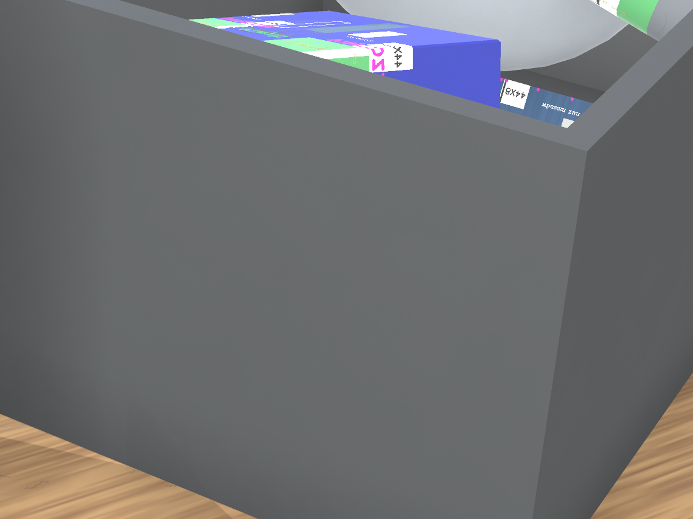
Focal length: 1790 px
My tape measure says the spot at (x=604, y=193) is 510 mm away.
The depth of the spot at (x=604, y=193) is 510 mm.
